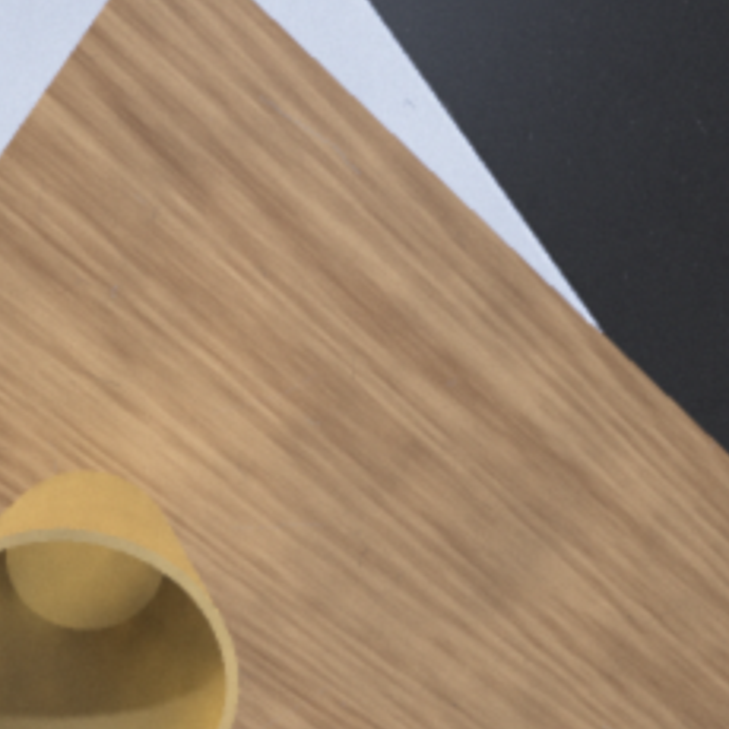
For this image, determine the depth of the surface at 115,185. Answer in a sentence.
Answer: The surface at 115,185 has a depth from the camera of 0.244 m.
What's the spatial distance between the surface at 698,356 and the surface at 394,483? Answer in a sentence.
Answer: Measured point to point, the surface at 698,356 and the surface at 394,483 are 1.091 m apart.
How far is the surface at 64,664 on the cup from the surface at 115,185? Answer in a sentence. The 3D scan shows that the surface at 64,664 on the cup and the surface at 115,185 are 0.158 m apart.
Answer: The Euclidean distance from the surface at 64,664 on the cup to the surface at 115,185 measures 0.158 m.
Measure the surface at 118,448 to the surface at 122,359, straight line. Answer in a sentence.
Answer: The vector from the surface at 118,448 to the surface at 122,359 has a length of 0.031 m.
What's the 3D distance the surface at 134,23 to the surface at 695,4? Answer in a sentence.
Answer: Between the surface at 134,23 and the surface at 695,4, the distance is 1.16 m.
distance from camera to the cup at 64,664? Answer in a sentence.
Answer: The z-distance from the camera to the cup at 64,664 is 0.254 m.
